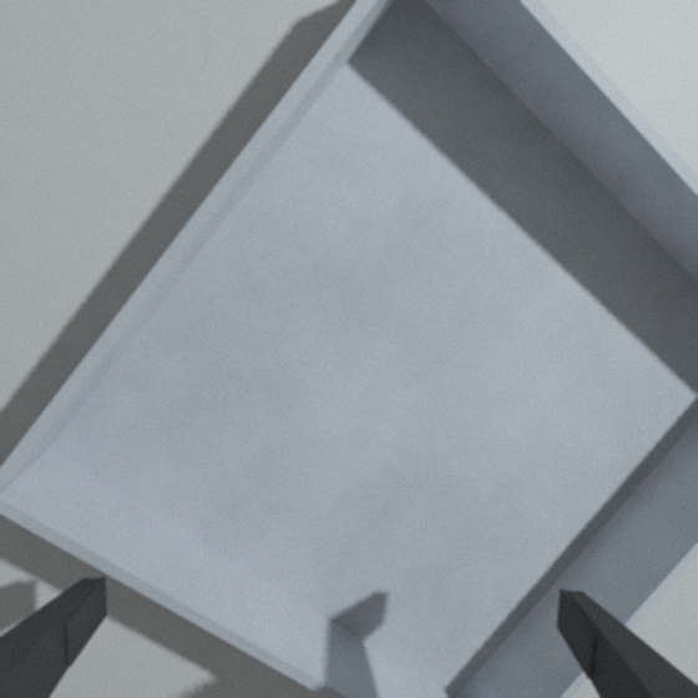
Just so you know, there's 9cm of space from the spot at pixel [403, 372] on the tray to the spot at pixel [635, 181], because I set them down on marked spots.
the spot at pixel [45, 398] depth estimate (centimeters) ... 16
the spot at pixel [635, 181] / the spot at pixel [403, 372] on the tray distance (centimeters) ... 9
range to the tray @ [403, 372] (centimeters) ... 17
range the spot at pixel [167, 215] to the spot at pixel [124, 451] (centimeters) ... 7
